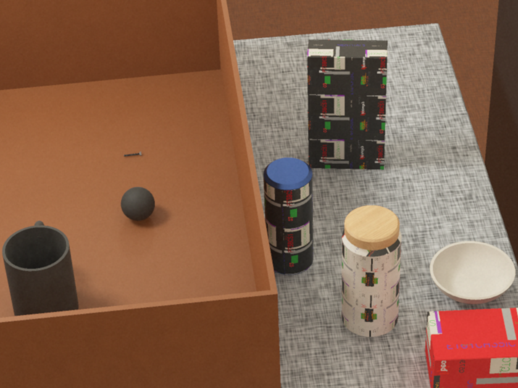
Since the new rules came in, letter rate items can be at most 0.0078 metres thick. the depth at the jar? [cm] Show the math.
Physical size ≈ 5.9 cm
Edge pixels: (342, 270), (399, 271)
Apparent size = √((399 - 342)² + (271 - 270)²) = 57 px
Focal length ≈ 1520 px
Distance from the camera = focal length · physical size / apparent size = 1520 · 5.9 / 57 = 157.3 cm
